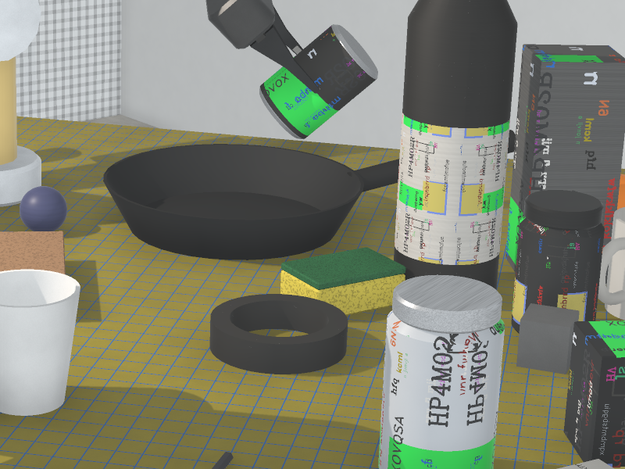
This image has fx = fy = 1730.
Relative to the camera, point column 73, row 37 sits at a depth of 209.2 inches.
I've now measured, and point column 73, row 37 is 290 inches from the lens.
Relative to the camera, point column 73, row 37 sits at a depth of 290 inches.
